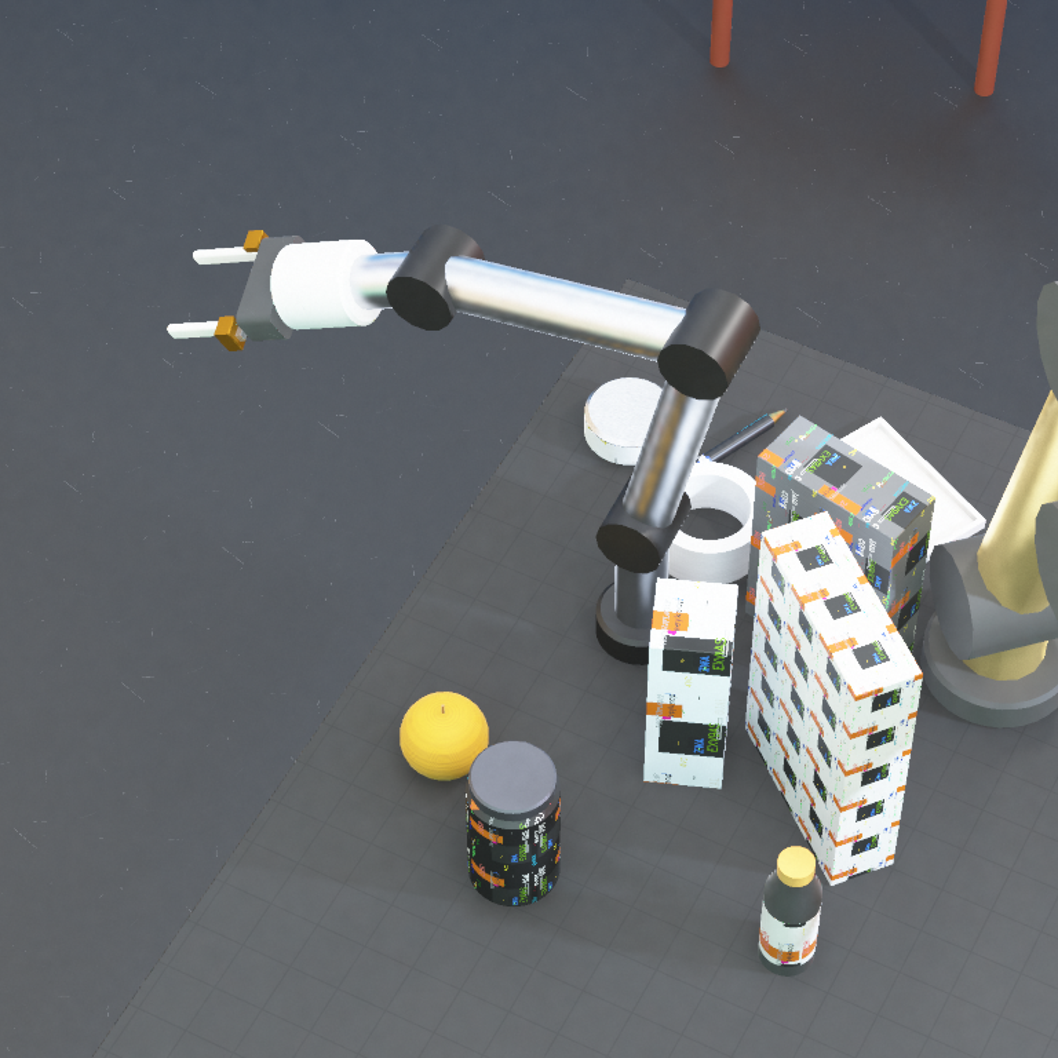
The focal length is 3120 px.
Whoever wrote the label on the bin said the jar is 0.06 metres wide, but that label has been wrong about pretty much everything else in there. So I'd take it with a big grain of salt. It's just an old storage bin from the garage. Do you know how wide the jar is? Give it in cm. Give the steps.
Depth ≈ 250.7 cm
Endpoints: (467, 823), (559, 823)
Span in the image = 559 - 467 = 92 px
Physical span = depth × span in the image / focal length = 250.7 × 92 / 3120 = 7.4 cm
